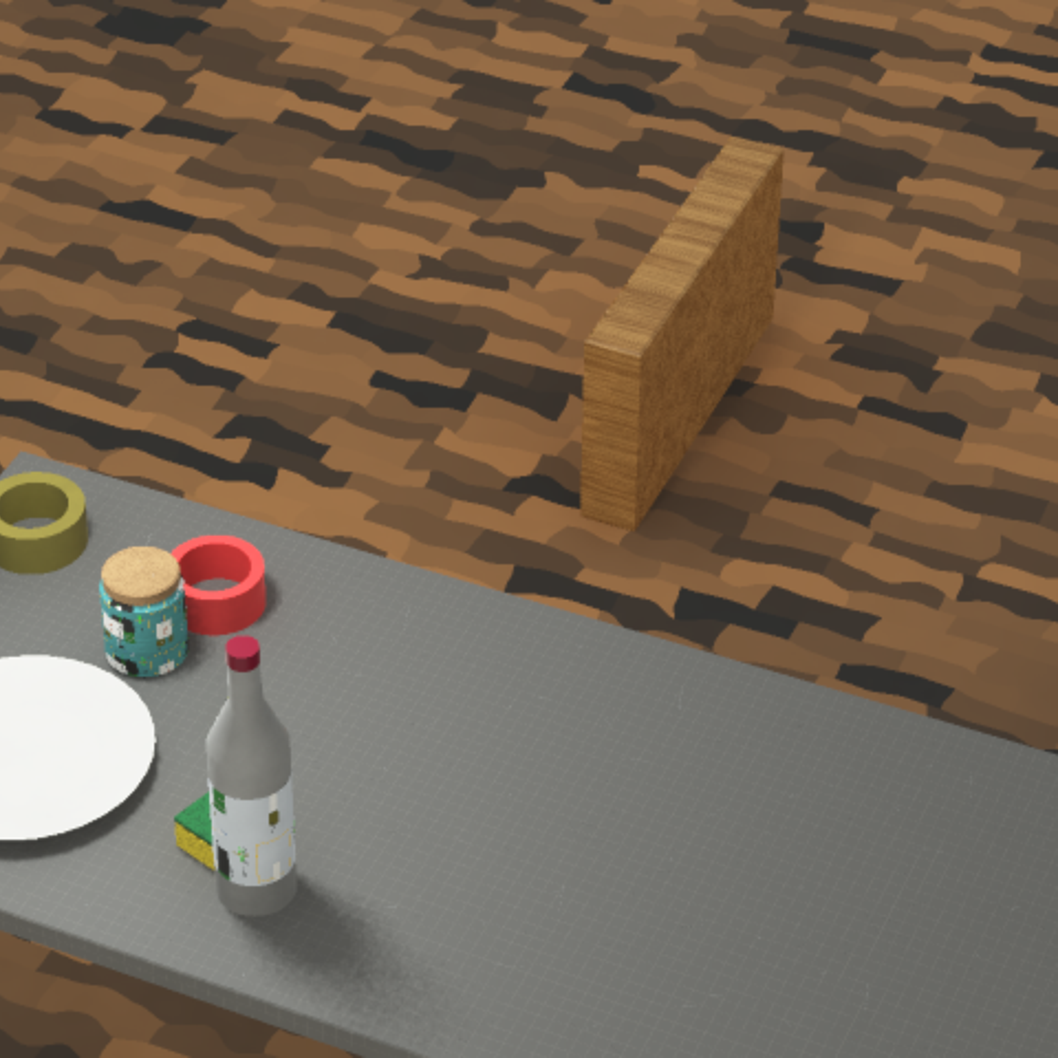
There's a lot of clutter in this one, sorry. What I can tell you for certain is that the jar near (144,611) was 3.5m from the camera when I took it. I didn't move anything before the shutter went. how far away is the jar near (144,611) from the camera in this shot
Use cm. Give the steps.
Distance ≈ 350.0 cm, as given
Answer: 350.0 cm
